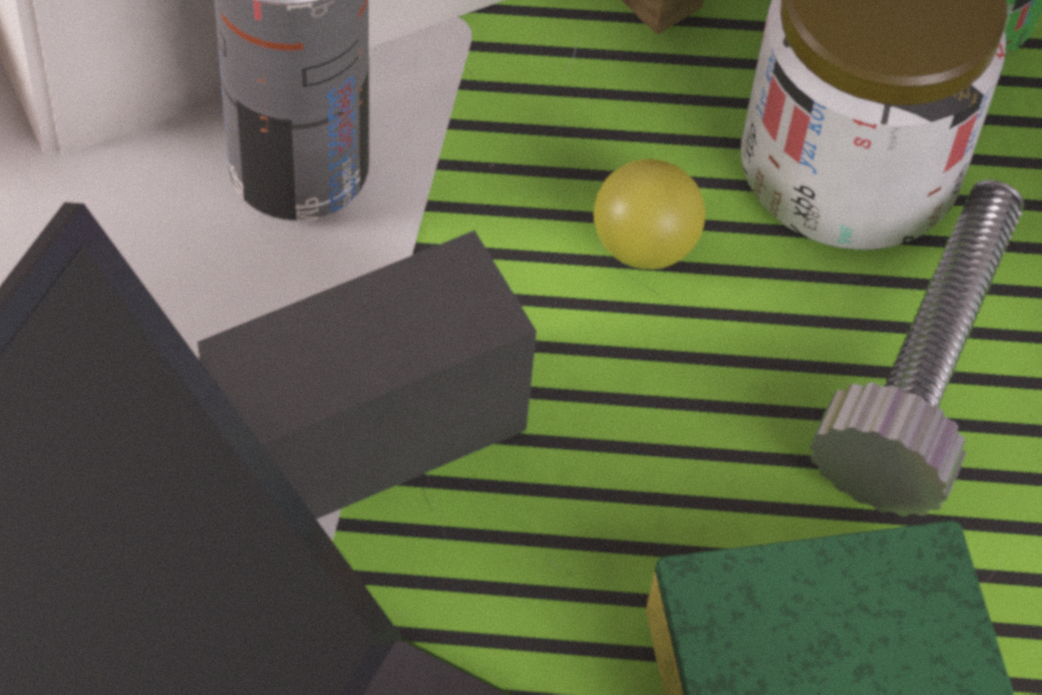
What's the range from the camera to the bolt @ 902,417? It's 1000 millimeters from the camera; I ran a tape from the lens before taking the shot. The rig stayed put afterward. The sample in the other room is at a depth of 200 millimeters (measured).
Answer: The stated value is 1000 millimeters.
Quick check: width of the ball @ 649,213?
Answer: 48 millimeters wide.
